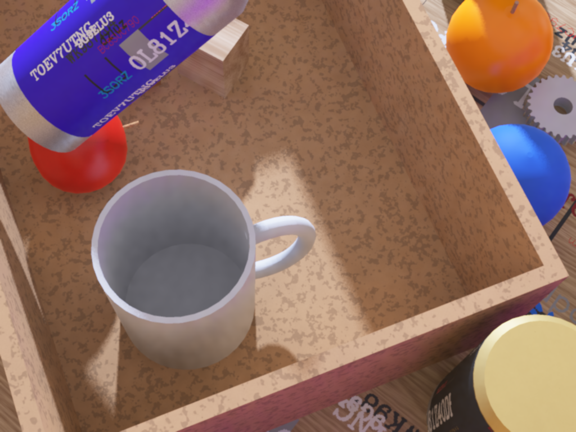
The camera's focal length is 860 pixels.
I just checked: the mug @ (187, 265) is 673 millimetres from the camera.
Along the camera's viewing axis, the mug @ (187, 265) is 673 millimetres out.
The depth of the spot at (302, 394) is 541 millimetres.
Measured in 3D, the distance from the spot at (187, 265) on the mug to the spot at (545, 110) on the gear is 329 millimetres.
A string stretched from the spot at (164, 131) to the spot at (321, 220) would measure 152 millimetres.
